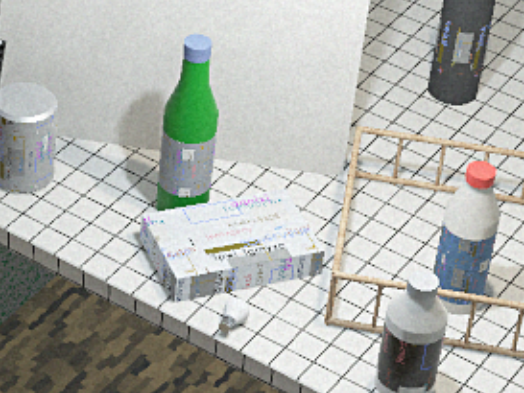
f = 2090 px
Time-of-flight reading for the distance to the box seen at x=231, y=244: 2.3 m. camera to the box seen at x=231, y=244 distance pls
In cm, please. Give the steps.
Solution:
Distance ≈ 230.0 cm (your figure)
Answer: 230.0 cm
